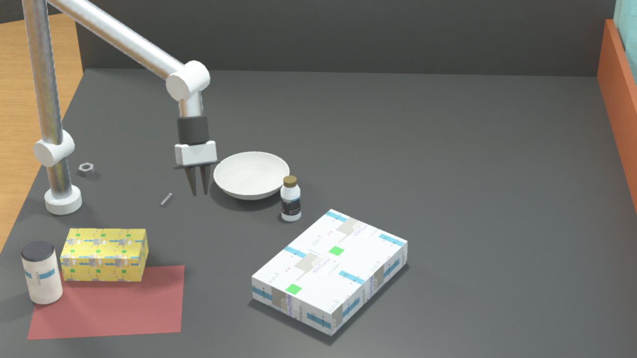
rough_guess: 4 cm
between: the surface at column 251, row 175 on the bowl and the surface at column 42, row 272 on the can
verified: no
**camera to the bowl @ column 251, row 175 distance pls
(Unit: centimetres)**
Around 265 cm.

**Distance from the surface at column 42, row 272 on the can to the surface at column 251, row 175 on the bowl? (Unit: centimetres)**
approx 61 cm

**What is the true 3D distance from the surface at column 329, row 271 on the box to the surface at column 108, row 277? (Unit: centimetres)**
About 47 cm.

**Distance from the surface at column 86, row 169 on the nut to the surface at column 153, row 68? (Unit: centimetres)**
Approximately 52 cm.

